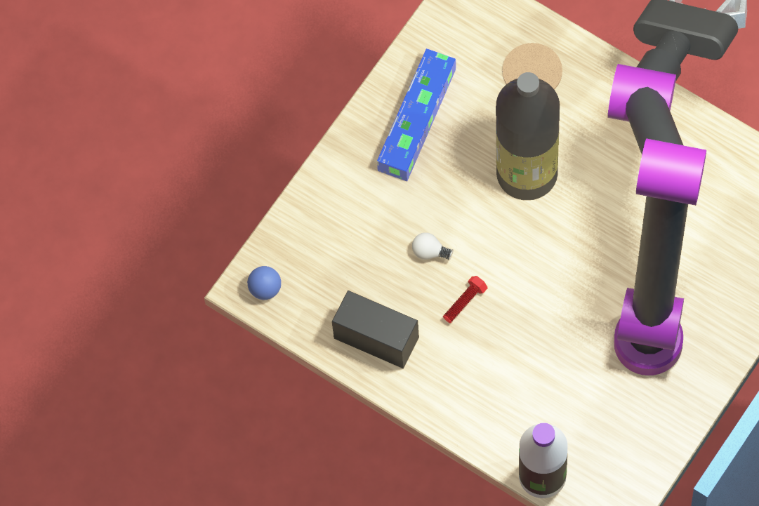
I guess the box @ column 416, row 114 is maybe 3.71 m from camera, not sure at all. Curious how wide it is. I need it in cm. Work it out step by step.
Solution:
Distance ≈ 519.4 cm
Edge pixels: (400, 107), (432, 121)
Size in the image = sqrt((432 - 400)^2 + (121 - 107)^2) = 35 px
Focal length ≈ 3630 px
True size = distance * size in the image / focal length = 519.4 * 35 / 3630 = 5.0 cm
